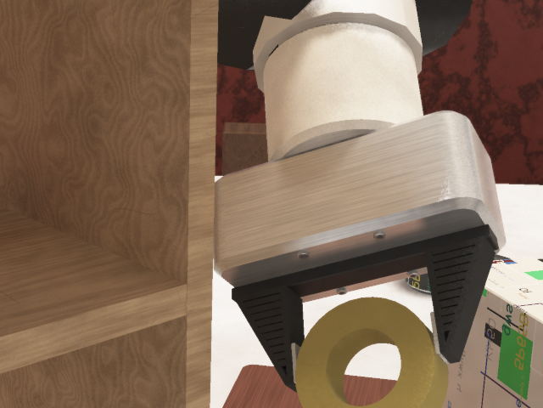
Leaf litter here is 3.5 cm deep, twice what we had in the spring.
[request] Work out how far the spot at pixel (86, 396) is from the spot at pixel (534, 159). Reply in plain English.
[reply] Straight line: 377.8 cm.
